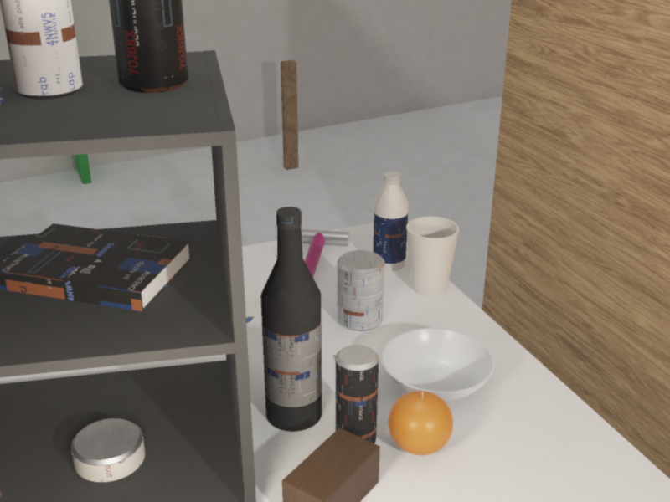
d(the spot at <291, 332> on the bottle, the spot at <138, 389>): 0.271 m
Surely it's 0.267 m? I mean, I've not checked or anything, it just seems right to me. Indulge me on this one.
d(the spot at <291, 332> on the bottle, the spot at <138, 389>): 0.271 m
